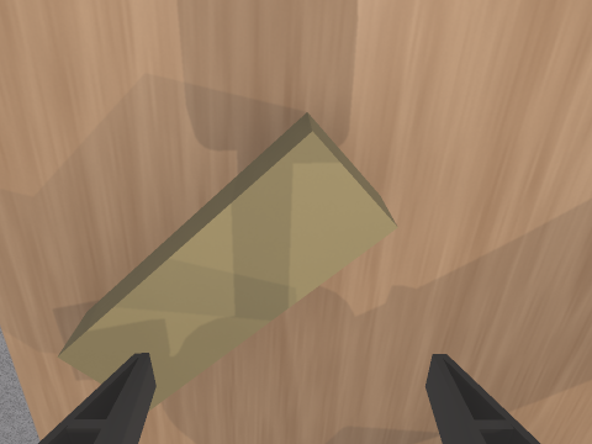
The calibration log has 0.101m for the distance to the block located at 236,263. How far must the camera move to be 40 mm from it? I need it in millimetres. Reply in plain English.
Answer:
That would be 61 mm.
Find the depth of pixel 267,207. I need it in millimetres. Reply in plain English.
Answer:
94 mm.
